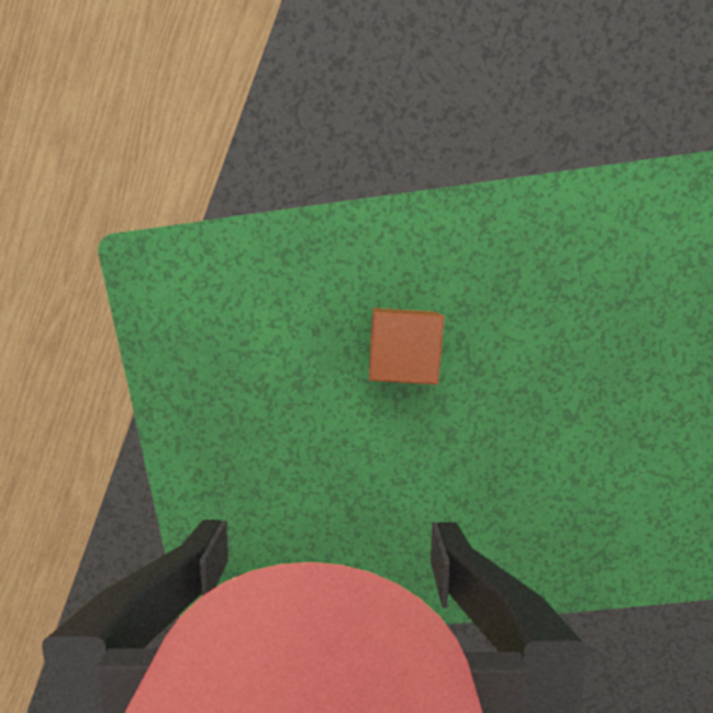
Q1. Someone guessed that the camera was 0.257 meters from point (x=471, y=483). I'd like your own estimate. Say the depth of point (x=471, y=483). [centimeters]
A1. about 31.6 cm

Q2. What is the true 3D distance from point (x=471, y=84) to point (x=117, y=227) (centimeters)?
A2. about 96.4 cm

